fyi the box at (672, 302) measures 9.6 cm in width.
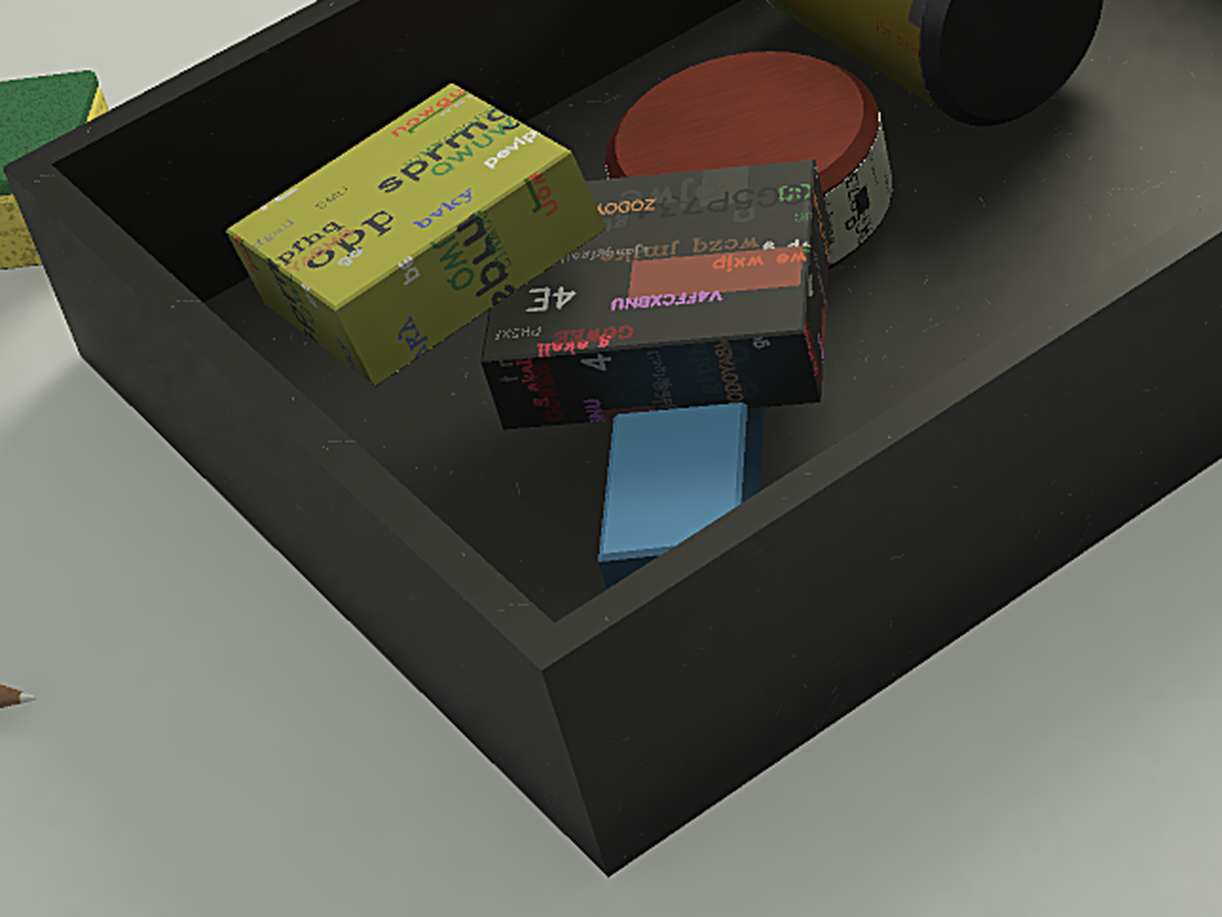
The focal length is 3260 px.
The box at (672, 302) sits 91.9 cm from the camera.
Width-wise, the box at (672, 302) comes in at 9.6 cm.
